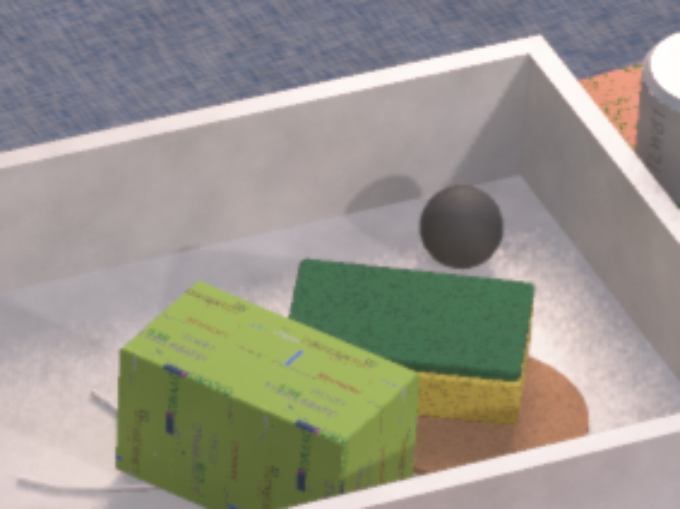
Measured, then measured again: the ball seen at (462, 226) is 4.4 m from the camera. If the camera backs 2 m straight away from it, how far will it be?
6.4 m.

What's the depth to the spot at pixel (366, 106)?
4.43 m.

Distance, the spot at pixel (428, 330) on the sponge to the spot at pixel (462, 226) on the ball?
0.11 m.

